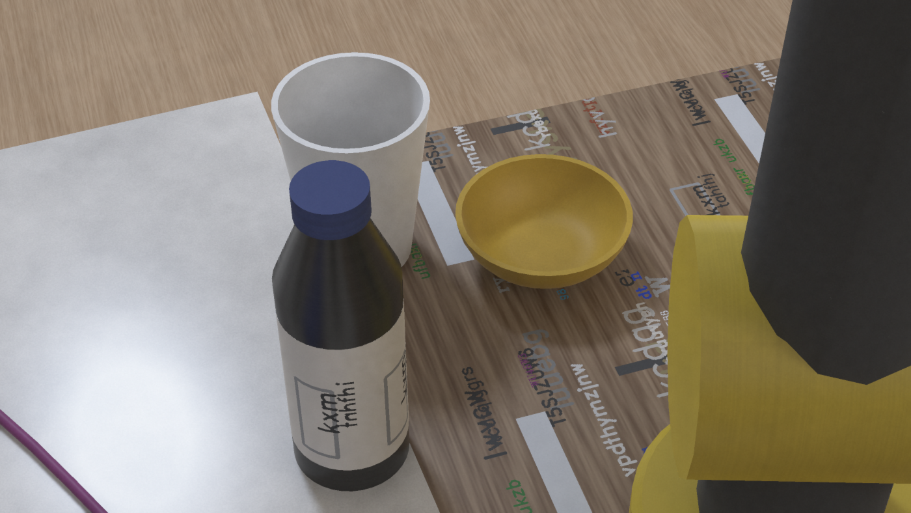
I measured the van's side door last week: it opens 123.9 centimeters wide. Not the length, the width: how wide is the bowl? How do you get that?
Distance from the camera ≈ 73.5 cm
Edges: (457, 221), (632, 221)
Apparent span = 632 - 457 = 175 px
Focal length ≈ 1520 px
Real span = distance from the camera * apparent span / focal length = 73.5 * 175 / 1520 = 8.5 cm
